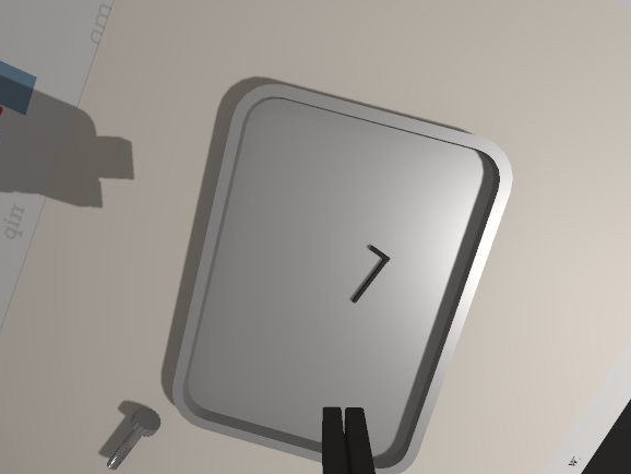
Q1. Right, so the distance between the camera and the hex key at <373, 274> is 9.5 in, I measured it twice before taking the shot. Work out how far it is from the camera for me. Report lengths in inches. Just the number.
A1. 9.5

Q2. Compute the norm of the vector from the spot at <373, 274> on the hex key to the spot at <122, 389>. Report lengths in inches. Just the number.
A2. 6.7

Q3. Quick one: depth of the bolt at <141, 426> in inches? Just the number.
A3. 10

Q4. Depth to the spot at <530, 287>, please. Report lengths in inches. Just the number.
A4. 9.6

